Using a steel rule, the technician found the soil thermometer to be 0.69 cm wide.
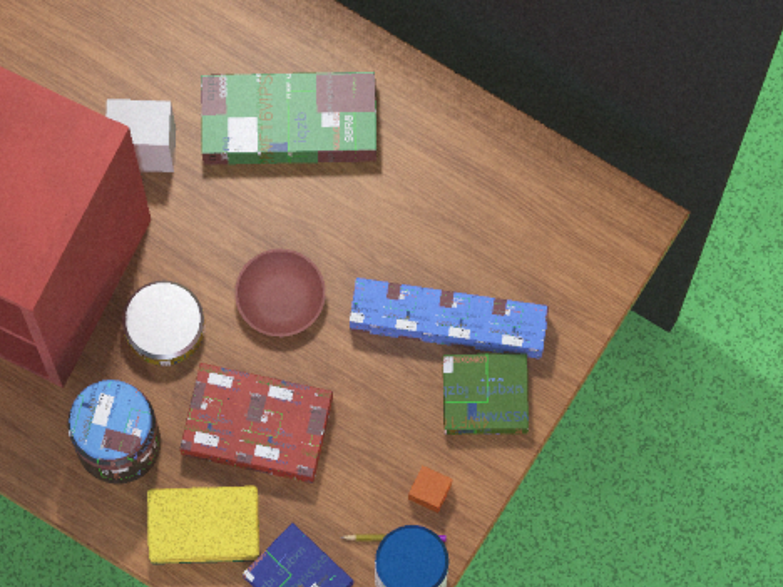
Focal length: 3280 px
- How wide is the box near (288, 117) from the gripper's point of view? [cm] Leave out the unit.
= 9
